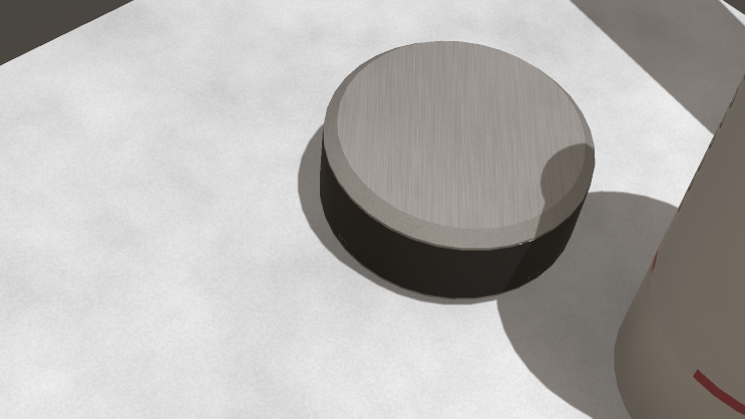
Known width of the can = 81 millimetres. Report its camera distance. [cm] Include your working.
Physical size = 8.1 cm (from the question)
Endpoints: (322, 151), (587, 189)
Apparent size = sqrt((587 - 322)^2 + (189 - 151)^2) = 268 px
Focal length: about 1060 px
Distance from the camera = focal length * physical size / apparent size = 1060 * 8.1 / 268 = 32.0 cm
